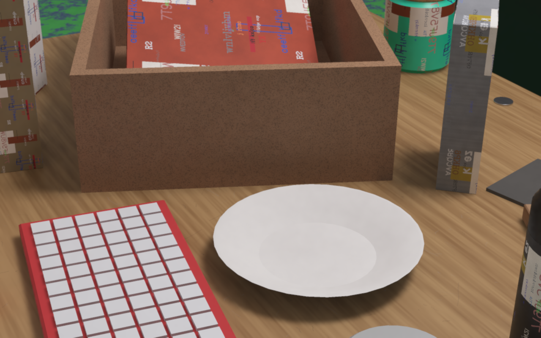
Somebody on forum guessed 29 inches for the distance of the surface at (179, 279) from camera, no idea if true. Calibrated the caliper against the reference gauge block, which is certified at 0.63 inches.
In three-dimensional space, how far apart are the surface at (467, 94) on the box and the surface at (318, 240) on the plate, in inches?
7.5 inches
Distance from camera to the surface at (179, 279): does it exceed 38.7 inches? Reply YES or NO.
NO
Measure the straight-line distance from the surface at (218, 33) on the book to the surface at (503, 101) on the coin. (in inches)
13.4 inches
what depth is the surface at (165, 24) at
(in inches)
42.4 inches
